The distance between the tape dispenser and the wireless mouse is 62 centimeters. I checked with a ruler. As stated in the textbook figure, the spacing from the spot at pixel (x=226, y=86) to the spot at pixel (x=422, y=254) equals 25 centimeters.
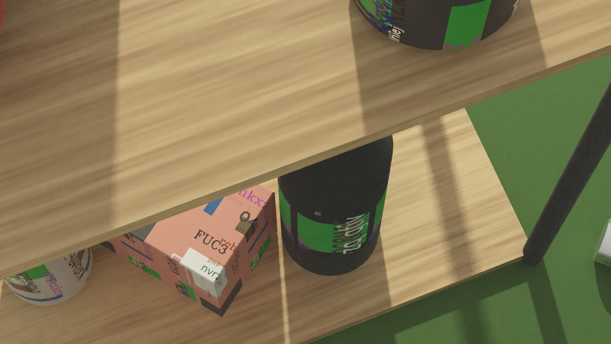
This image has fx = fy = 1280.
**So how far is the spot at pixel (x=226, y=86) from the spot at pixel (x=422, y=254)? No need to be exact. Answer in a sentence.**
The stated value is 25 centimeters.

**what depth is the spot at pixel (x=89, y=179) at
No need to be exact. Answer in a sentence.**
The camera is 38 centimeters from the spot at pixel (x=89, y=179).

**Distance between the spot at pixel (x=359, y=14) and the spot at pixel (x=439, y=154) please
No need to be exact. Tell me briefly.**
25 centimeters

